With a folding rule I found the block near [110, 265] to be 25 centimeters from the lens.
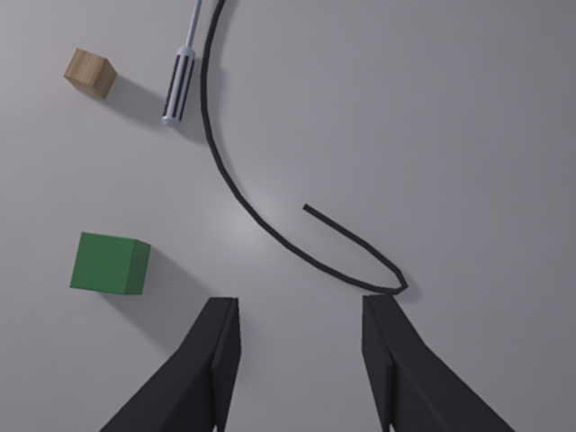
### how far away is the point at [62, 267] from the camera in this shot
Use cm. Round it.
about 28 centimeters

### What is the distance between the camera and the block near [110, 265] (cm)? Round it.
25 centimeters

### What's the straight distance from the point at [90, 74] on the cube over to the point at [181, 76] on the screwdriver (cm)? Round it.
about 6 centimeters

